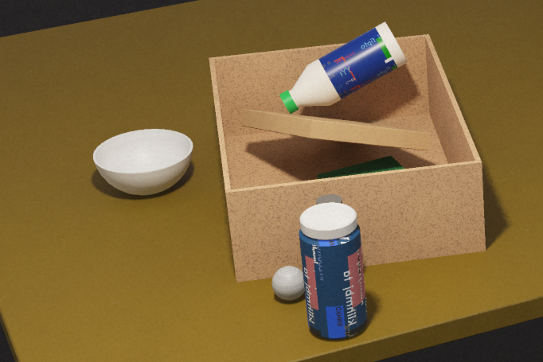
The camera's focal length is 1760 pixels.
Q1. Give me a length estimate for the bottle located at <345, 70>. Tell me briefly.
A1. Approximately 0.6 ft.

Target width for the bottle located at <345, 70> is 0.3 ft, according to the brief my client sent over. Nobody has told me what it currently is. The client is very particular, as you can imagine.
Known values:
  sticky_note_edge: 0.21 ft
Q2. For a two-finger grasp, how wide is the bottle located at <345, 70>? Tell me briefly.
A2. About 0.2 ft.

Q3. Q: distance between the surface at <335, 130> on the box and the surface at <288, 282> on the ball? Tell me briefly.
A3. The distance is about 0.8 ft.

